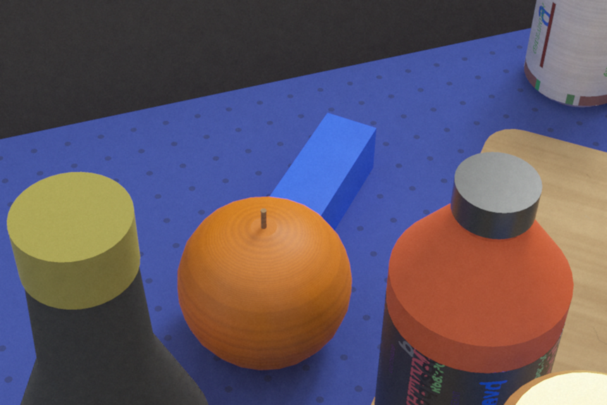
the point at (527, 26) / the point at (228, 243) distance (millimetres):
488
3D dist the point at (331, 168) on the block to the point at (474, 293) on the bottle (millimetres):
194
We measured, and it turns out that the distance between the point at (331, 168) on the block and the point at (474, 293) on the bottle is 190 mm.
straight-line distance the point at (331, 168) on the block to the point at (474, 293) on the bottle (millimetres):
190
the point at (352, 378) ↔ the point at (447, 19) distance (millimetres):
408
